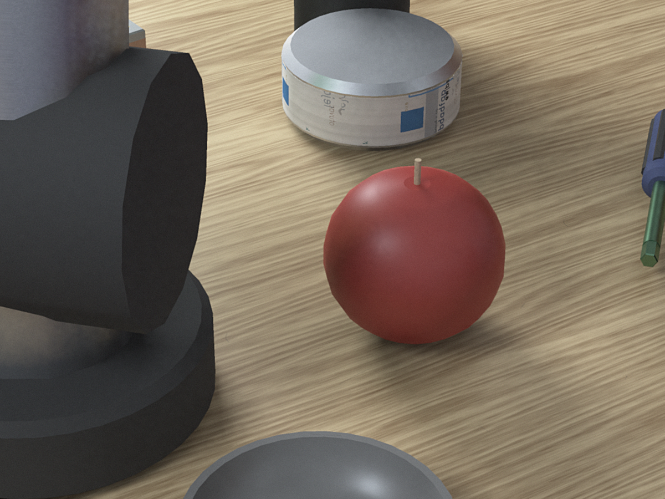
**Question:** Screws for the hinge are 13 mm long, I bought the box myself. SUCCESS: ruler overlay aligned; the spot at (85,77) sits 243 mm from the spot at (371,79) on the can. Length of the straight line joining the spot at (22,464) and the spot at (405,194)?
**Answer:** 169 mm.

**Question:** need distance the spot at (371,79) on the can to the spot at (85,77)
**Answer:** 243 mm.

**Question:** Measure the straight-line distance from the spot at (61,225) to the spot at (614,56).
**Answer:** 405 mm.

